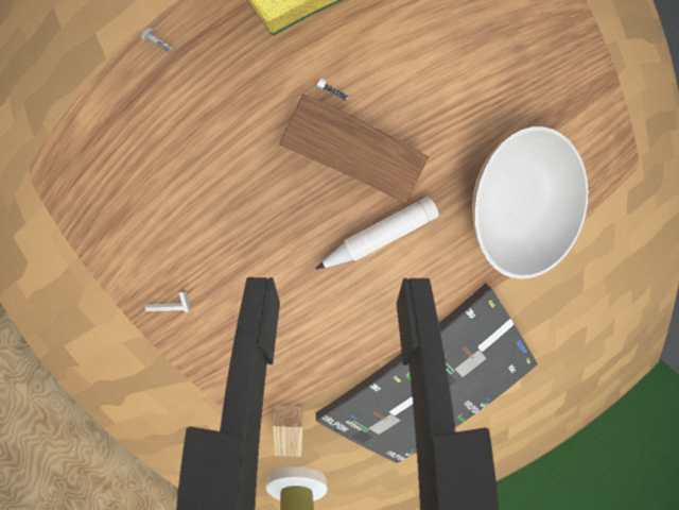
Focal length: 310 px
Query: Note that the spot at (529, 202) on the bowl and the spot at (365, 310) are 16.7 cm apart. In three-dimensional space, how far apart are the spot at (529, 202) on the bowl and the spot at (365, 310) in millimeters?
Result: 167
